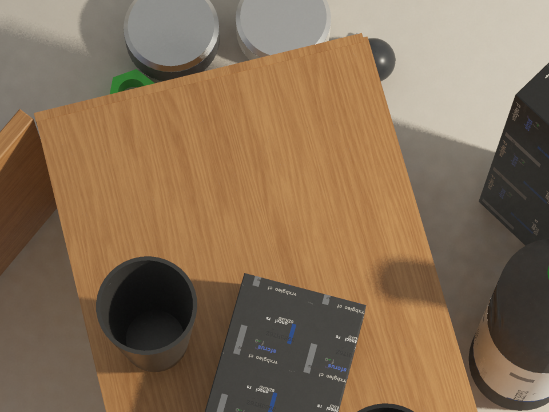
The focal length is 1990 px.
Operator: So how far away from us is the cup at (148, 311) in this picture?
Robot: ~1.49 m
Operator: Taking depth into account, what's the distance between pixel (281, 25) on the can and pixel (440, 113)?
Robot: ~0.16 m
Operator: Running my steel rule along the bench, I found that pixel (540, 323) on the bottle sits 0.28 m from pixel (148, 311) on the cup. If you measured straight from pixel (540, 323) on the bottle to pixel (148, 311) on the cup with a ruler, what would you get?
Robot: 0.28 m
